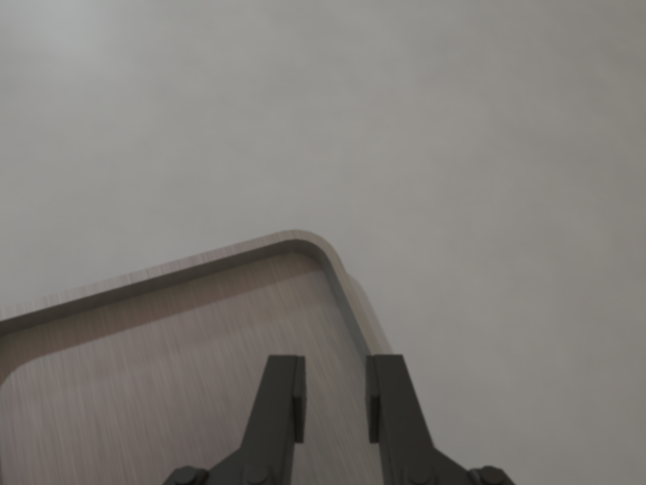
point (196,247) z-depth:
245 millimeters
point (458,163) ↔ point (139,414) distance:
241 millimeters
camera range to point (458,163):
308 millimeters
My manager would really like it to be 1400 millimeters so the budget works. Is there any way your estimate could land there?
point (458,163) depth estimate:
308 millimeters
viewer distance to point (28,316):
197 millimeters
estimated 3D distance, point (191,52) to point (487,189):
219 millimeters
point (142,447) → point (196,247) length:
99 millimeters
